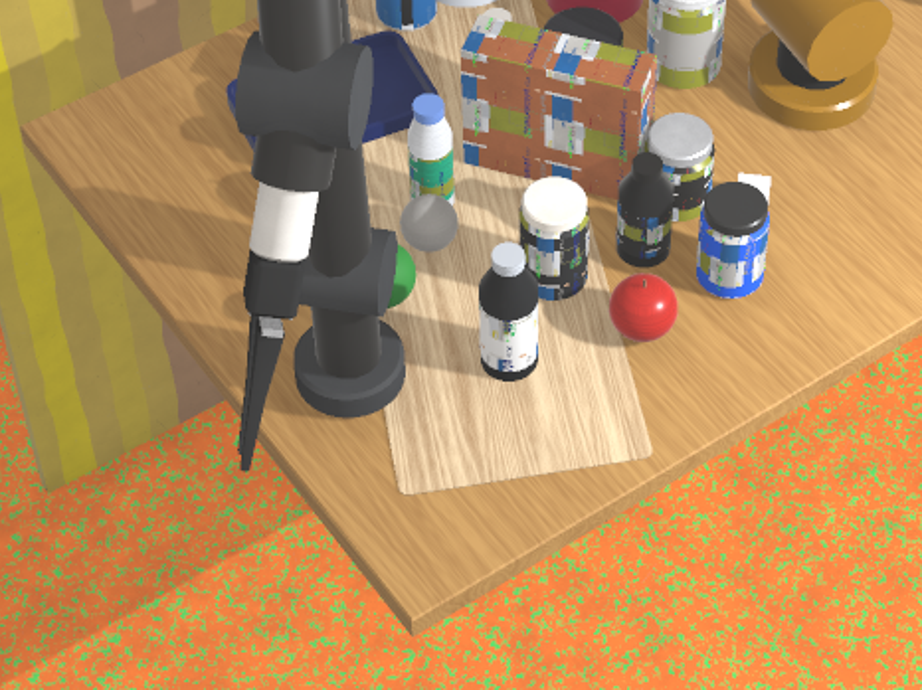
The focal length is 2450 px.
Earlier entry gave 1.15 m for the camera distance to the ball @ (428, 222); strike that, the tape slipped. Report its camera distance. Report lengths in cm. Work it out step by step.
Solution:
Physical size ≈ 5.4 cm
Edge pixels: (409, 203), (448, 242)
Size in pixels = √((448 − 409)² + (242 − 203)²) = 55 px
Distance = focal length × physical size / size in pixels = 2450 × 5.4 / 55 = 240.5 cm
